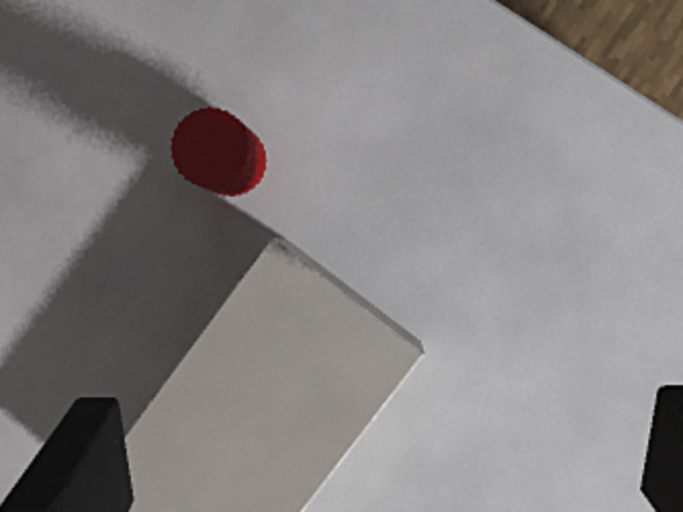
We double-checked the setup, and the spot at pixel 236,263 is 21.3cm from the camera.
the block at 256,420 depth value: 18.1cm.
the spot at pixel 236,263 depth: 21.3cm.
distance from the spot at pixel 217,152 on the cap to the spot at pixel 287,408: 7.8cm.
